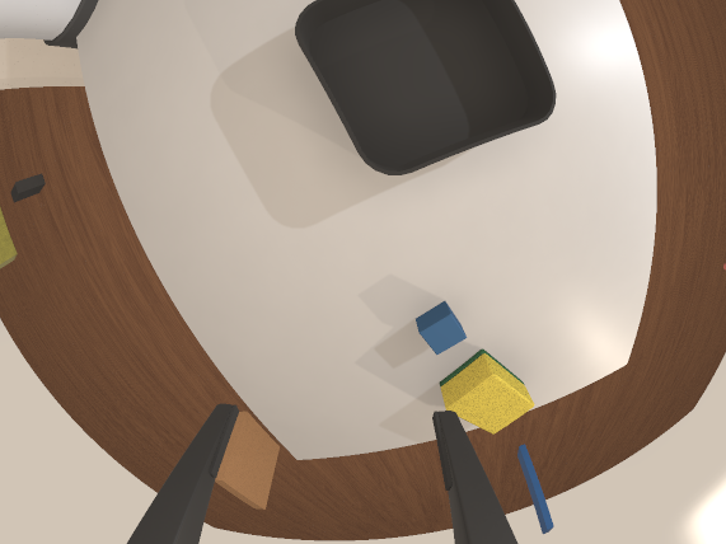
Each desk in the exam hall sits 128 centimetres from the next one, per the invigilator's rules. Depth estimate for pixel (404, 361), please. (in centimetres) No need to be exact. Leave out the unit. 26
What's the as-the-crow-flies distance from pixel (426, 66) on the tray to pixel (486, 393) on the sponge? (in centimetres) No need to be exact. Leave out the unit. 27
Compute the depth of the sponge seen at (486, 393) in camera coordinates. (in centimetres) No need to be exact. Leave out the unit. 23
